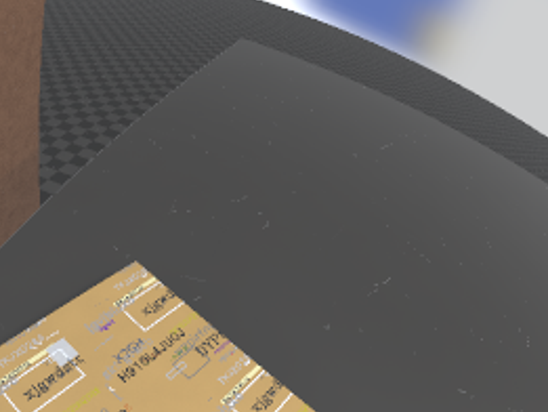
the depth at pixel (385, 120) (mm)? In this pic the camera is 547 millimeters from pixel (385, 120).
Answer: 547 millimeters
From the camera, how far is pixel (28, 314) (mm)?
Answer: 194 millimeters
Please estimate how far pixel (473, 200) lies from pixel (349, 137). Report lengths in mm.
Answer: 151 millimeters
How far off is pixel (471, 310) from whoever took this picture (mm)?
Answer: 312 millimeters
